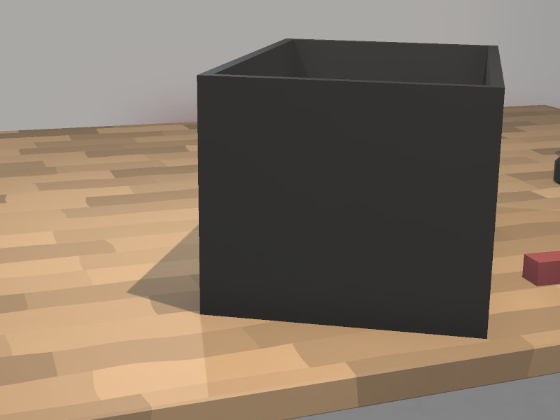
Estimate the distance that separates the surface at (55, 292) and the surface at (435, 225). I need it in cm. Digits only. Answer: 37.7
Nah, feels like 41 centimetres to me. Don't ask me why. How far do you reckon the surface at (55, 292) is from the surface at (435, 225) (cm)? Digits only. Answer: 37.7
